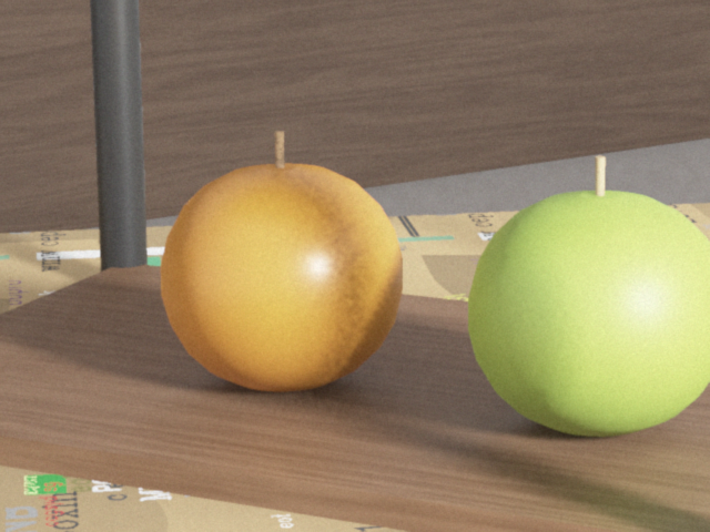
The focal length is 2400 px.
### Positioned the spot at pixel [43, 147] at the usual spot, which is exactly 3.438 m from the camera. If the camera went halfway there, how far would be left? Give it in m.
1.719 m.

